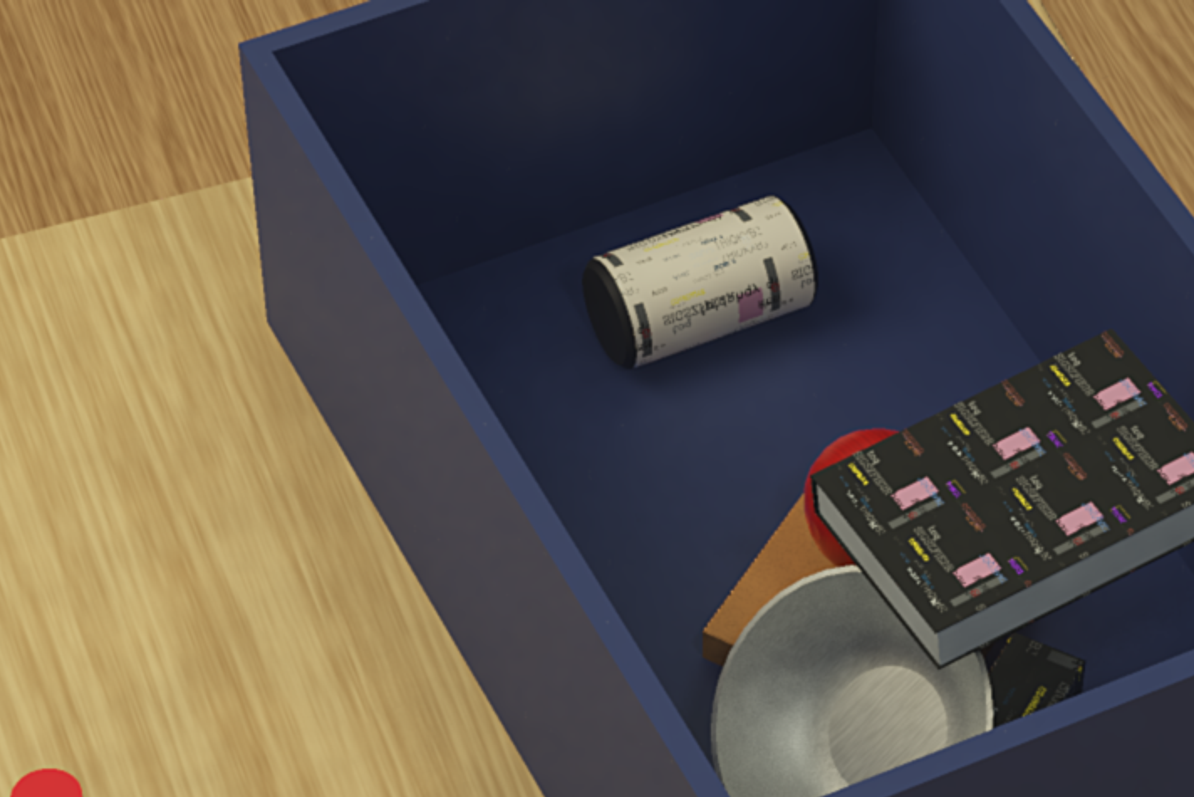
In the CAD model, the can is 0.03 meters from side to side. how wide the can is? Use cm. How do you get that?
Actual span = 3.0 cm, as given
No estimate is needed, so the answer is 3.0 cm.
